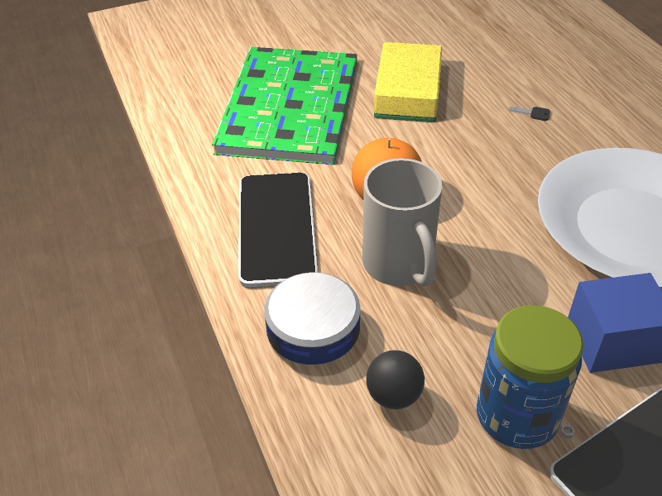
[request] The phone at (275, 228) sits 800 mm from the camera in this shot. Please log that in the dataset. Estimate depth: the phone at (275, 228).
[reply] 800 mm.
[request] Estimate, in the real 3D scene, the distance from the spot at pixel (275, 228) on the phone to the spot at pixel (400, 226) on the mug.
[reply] Approximately 155 mm.
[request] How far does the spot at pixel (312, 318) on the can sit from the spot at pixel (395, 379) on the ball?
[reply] Approximately 97 mm.
